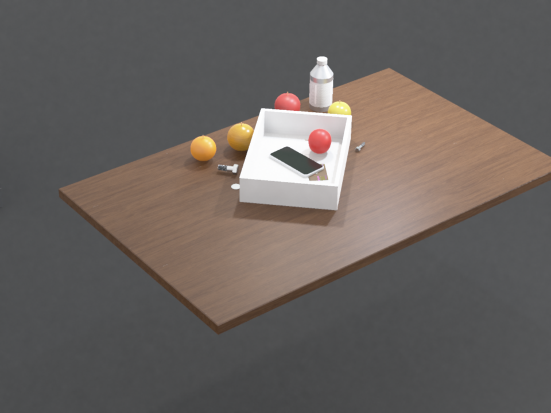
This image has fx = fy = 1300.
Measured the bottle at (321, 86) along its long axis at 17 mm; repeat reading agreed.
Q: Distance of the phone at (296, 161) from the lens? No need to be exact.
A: 360 centimetres
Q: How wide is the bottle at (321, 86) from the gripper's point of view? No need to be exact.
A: 7 centimetres
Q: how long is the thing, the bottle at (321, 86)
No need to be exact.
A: 17 mm can't be right. It looks like about 17 centimetres.
